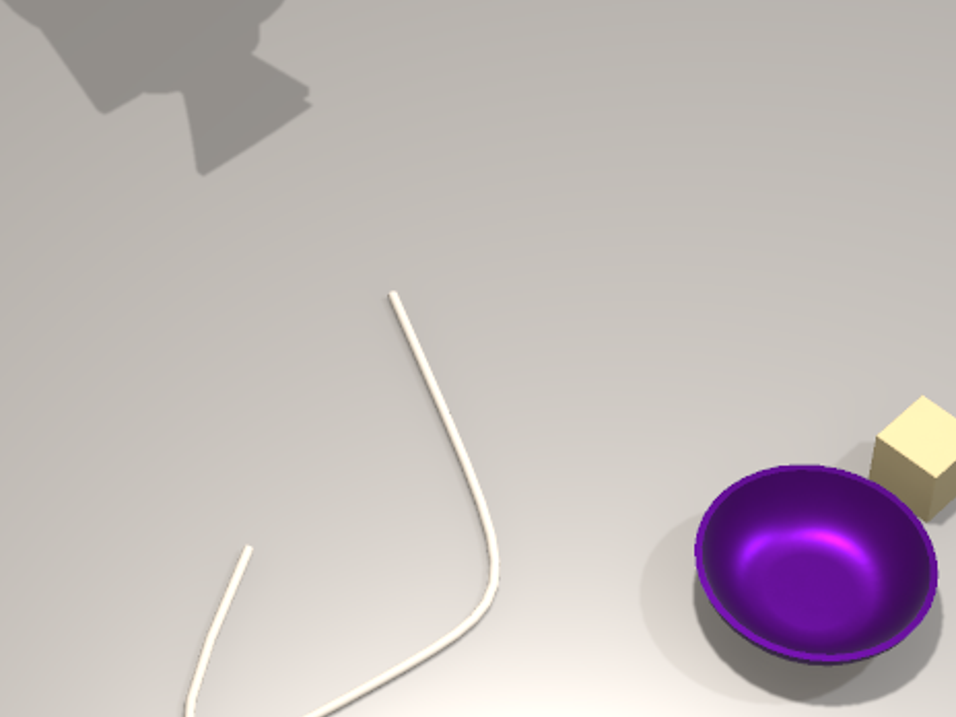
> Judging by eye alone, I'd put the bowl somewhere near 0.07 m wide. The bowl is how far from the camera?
1.37 m.
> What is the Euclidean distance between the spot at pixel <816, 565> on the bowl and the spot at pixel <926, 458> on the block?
0.06 m.
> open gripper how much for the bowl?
0.1 m.
